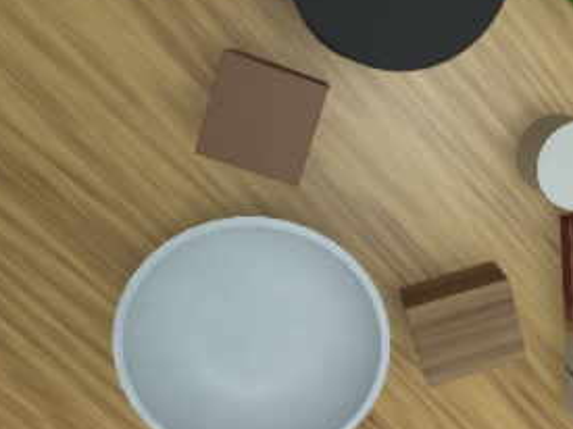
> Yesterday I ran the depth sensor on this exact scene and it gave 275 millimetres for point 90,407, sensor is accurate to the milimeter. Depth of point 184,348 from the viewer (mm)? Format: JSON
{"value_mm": 263}
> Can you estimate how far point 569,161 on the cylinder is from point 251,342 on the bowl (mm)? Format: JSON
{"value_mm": 125}
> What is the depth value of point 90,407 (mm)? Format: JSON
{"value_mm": 275}
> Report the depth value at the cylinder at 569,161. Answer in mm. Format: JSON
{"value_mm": 222}
